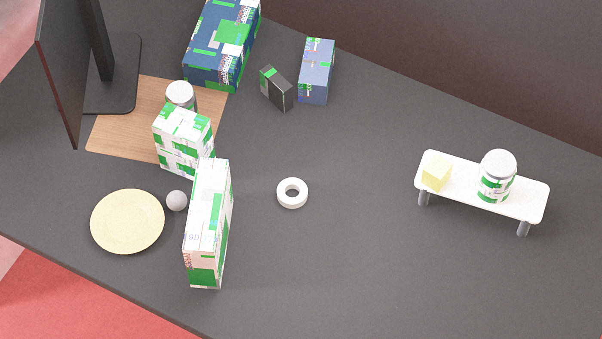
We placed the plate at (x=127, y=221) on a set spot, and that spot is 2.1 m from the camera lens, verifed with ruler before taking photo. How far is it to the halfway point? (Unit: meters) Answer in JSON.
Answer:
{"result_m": 1.05}
